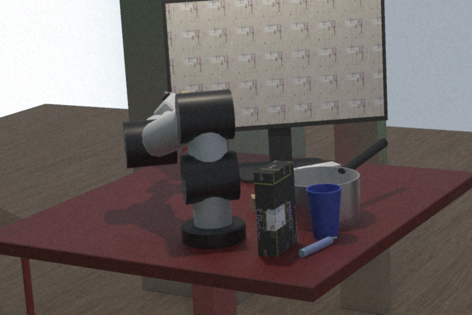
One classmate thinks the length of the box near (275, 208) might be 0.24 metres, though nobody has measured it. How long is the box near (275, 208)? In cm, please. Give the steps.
Distance from the camera ≈ 236.2 cm
Edge pixels: (273, 161), (278, 256)
Apparent size = √((278 - 273)² + (256 - 161)²) = 95 px
Focal length ≈ 1200 px
Real size = distance from the camera · apparent size / focal length = 236.2 · 95 / 1200 = 18.7 cm
